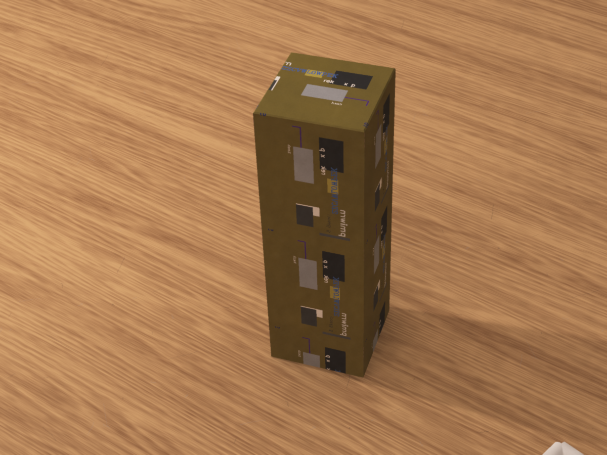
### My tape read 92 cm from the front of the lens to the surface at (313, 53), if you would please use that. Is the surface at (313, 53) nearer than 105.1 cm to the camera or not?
Yes.

